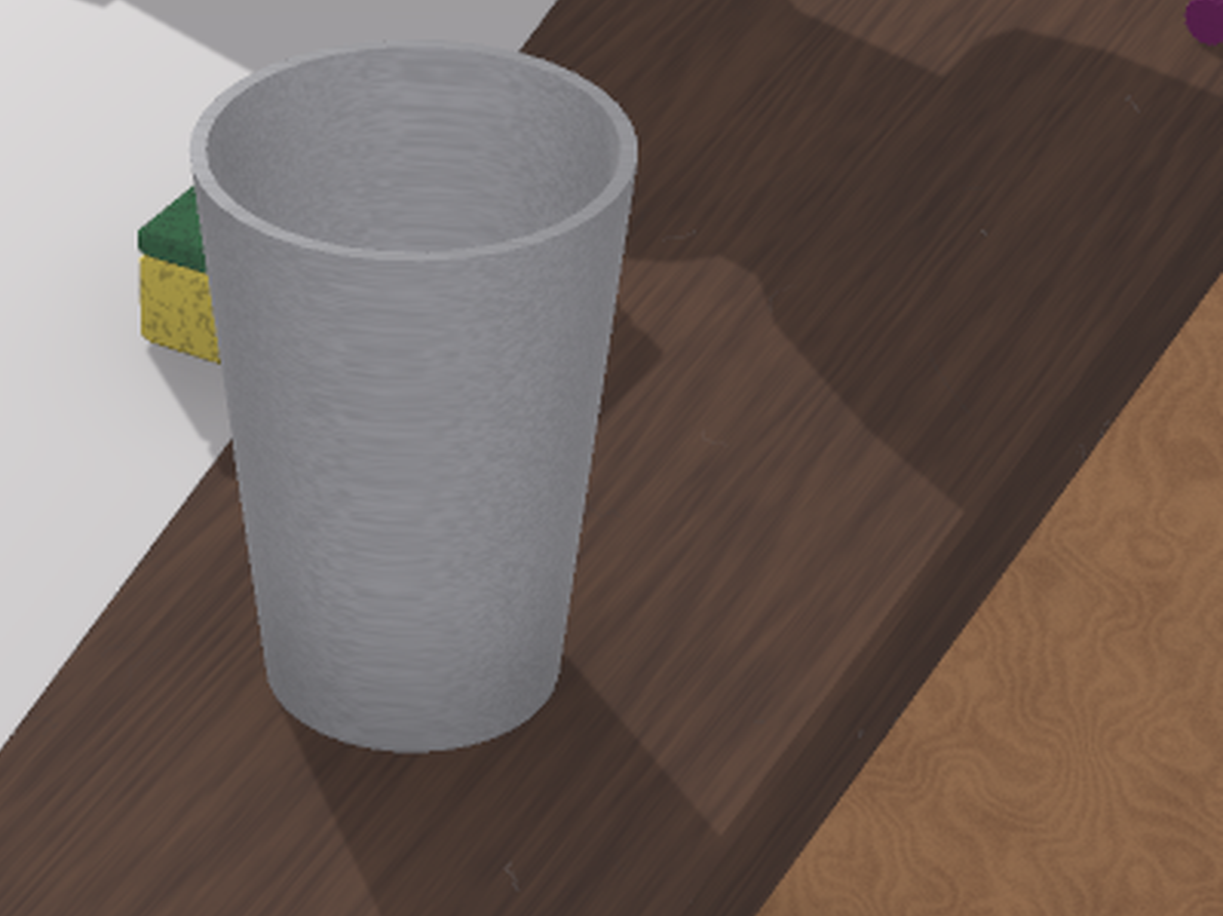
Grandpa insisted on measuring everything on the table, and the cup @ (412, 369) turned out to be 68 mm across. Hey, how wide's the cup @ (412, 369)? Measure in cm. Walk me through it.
Actual size ~ 6.8 cm (your figure)
No estimate is needed, so the answer is 6.8 cm.
